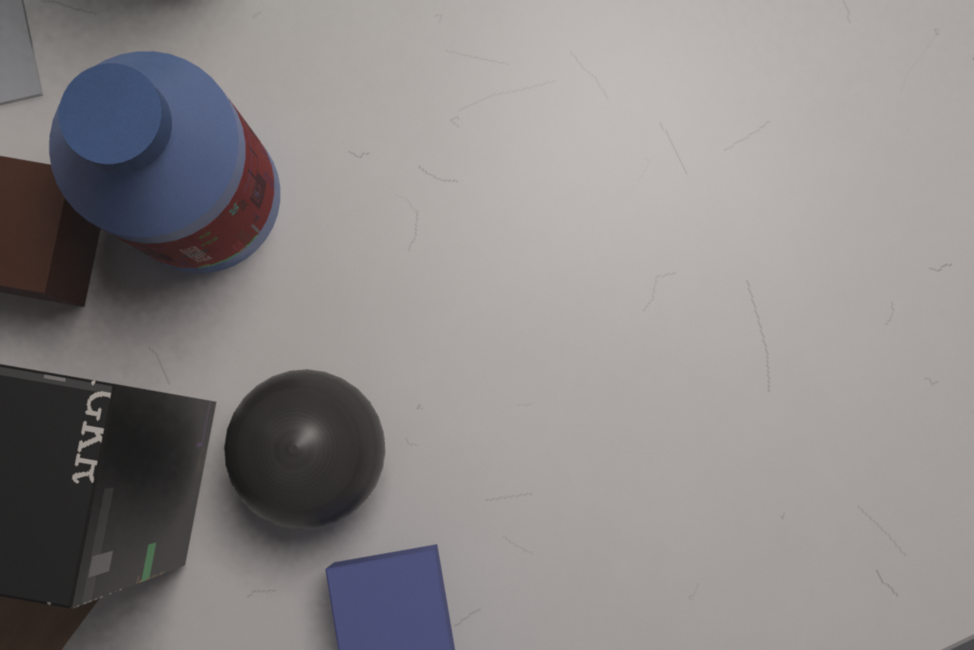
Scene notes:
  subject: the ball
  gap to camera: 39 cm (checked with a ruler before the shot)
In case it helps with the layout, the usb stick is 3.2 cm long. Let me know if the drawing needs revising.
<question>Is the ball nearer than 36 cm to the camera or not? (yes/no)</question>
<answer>No</answer>
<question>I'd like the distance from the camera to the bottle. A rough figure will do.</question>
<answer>35 cm.</answer>
